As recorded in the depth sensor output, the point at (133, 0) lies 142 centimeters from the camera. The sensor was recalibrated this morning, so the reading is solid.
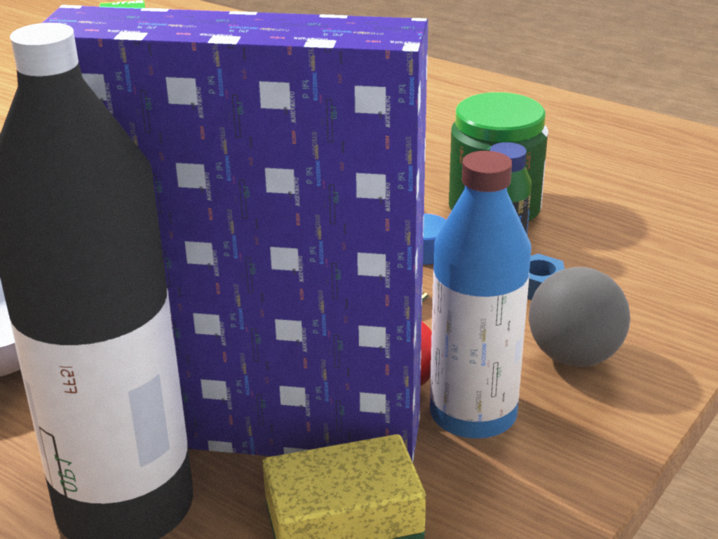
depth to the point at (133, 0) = 142 centimeters
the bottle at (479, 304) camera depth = 63 centimeters
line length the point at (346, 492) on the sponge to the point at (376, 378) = 7 centimeters
